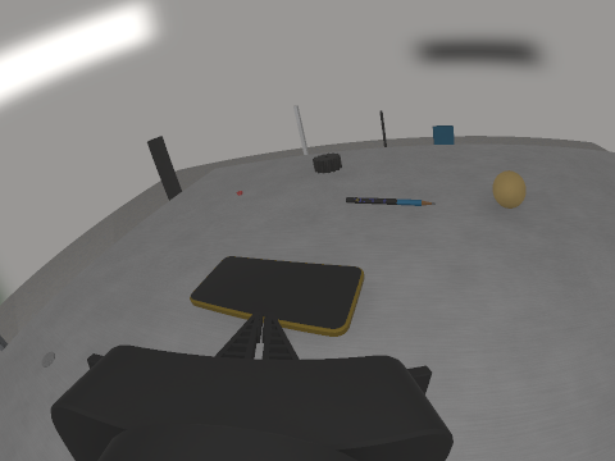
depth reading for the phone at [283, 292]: 9 in
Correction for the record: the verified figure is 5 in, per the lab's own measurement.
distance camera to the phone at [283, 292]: 5 in
